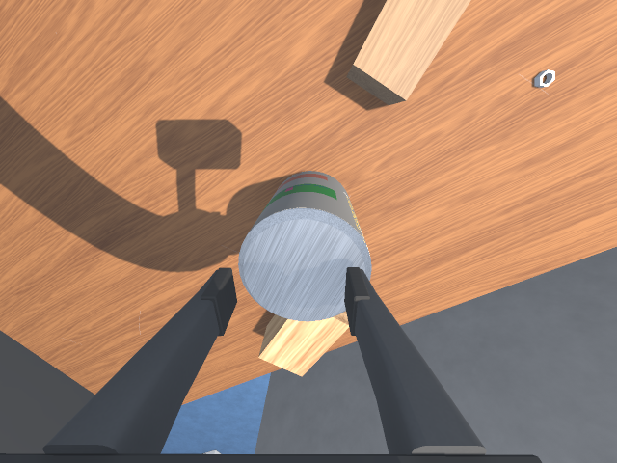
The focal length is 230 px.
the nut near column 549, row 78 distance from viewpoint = 6.8 inches
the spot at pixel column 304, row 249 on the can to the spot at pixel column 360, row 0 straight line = 7 inches
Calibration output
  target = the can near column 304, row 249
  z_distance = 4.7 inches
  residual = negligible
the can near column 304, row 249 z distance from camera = 4.7 inches
